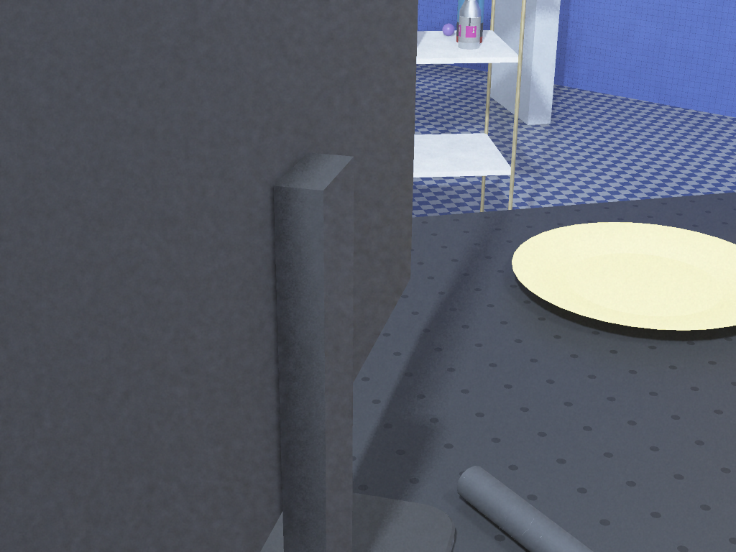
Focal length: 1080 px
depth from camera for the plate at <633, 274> 1109 millimetres from the camera.
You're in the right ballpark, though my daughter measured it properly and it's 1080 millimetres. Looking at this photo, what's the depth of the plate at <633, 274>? 1080 millimetres from the camera.
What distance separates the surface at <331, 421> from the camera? That's 565 millimetres.
